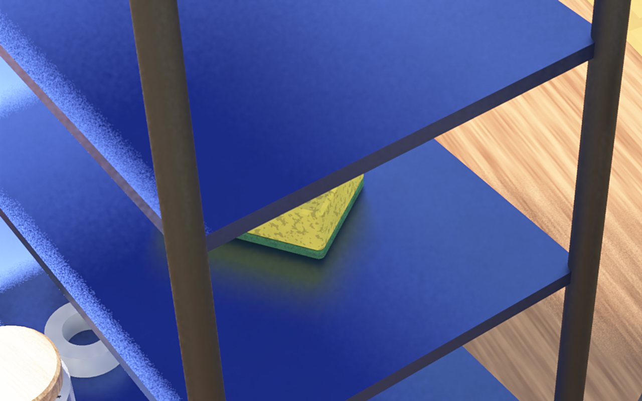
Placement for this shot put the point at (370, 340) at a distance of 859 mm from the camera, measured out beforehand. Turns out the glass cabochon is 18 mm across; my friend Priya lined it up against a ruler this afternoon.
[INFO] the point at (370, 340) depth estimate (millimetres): 859
